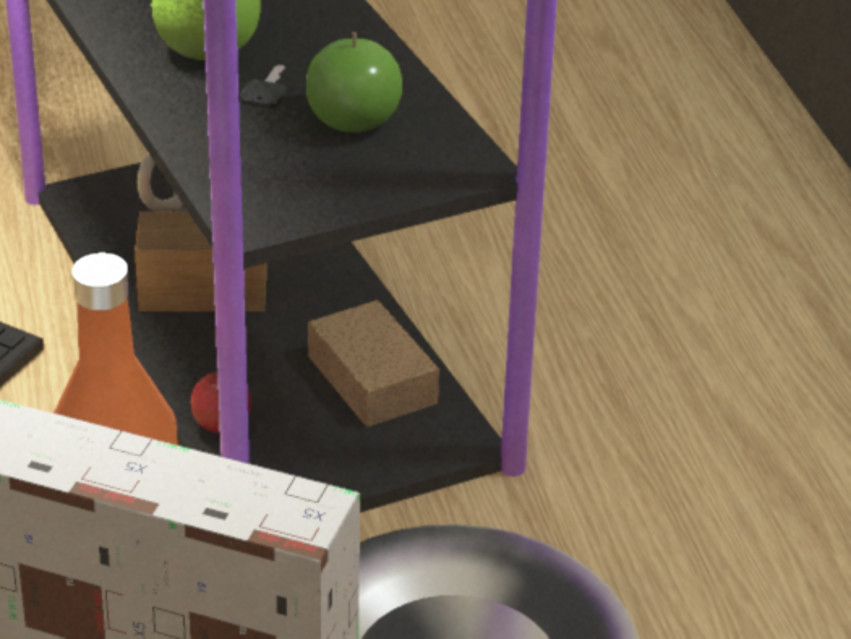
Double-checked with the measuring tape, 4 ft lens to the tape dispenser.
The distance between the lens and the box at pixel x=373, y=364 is 5 ft.
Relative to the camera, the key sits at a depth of 5 ft.
